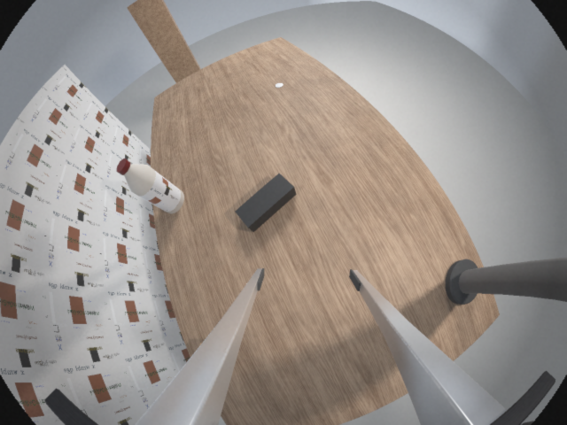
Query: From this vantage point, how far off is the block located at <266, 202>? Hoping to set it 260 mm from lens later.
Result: 372 mm
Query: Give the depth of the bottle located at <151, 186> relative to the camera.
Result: 346 mm
